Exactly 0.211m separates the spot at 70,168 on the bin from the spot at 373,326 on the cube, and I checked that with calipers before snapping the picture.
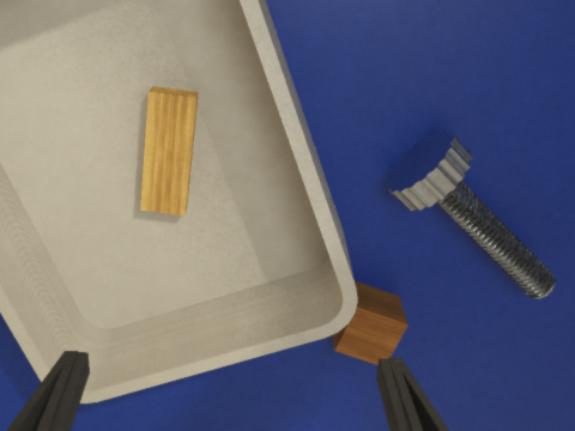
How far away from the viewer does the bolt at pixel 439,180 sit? Roughly 0.377m
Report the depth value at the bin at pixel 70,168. Roughly 0.416m
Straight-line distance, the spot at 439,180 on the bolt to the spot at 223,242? Roughly 0.142m
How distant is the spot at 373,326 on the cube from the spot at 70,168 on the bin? 0.211m
